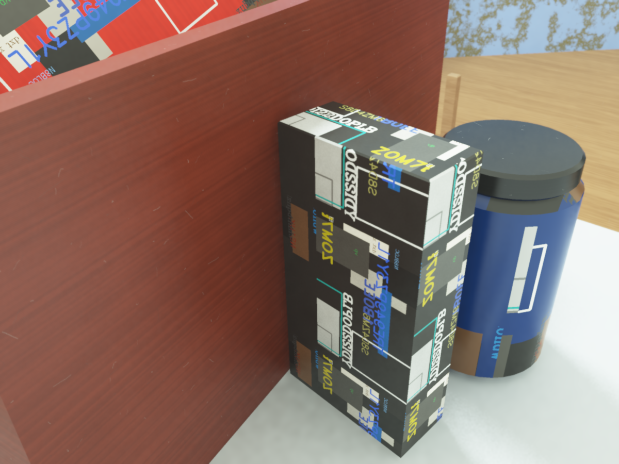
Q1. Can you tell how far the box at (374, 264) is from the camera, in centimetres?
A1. 27.1 cm

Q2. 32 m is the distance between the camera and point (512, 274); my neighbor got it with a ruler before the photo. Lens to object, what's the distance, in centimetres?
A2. It looks closer to 31.7 cm, so I'd double-check that 32 m.

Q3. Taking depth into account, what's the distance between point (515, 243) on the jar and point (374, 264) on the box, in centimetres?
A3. 8.6 cm

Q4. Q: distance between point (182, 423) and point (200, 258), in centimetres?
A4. 8.6 cm

